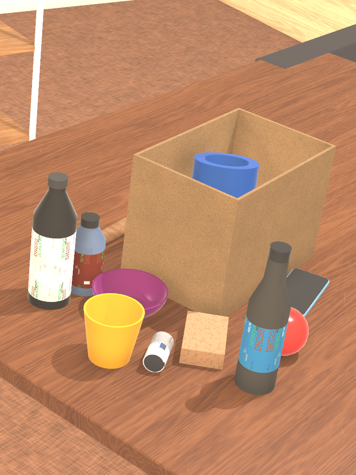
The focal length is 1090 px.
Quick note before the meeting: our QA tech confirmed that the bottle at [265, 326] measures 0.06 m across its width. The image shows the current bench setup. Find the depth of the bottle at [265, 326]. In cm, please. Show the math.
Real span = 6.0 cm (your figure)
Endpoints: (246, 313), (287, 322)
Span in pixels = √((287 − 246)² + (322 − 313)²) = 42 px
Distance = focal length × real span ÷ span in pixels = 1090 × 6.0 ÷ 42 = 155.7 cm
